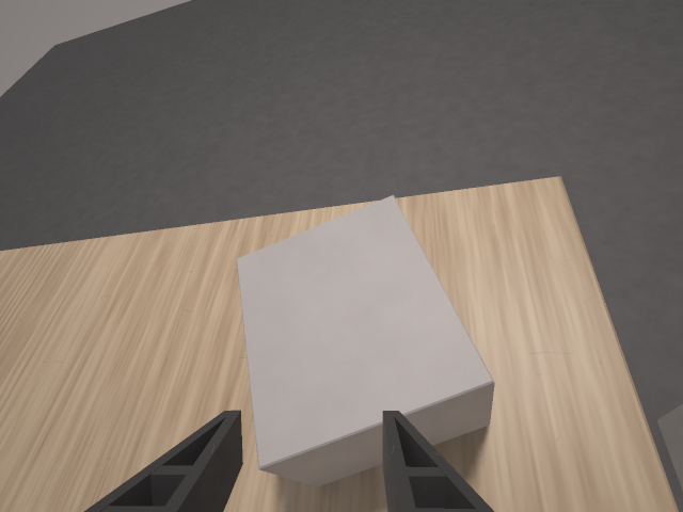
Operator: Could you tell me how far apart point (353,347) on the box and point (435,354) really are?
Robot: Around 4.1 cm.
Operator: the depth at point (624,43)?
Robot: Around 176.1 cm.
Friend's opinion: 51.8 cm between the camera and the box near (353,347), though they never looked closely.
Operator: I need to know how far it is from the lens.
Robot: Around 19.3 cm.
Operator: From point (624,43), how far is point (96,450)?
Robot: Around 239.9 cm.
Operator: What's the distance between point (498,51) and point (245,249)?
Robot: Around 216.1 cm.
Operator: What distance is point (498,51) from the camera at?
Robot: Around 200.4 cm.
